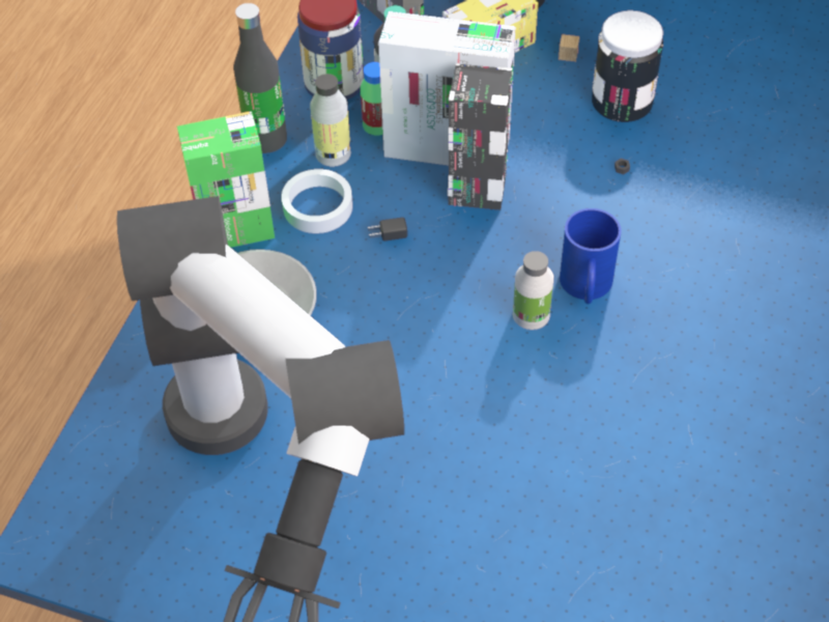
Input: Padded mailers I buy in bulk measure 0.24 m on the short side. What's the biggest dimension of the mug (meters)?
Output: Around 0.12 m
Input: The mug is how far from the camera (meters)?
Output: Around 1.66 m
